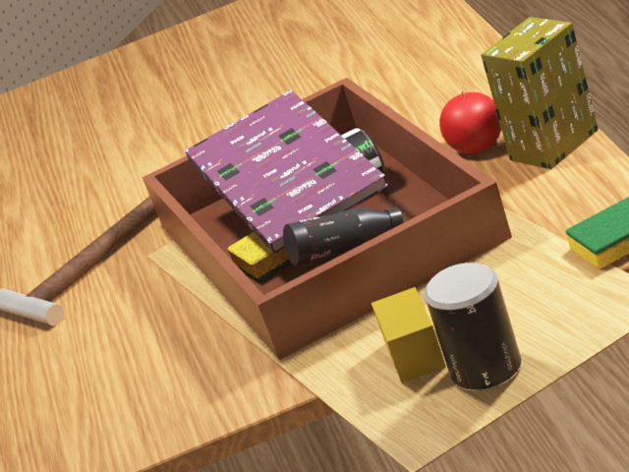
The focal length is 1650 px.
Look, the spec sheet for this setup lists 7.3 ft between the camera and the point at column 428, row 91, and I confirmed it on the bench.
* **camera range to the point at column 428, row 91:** 7.3 ft
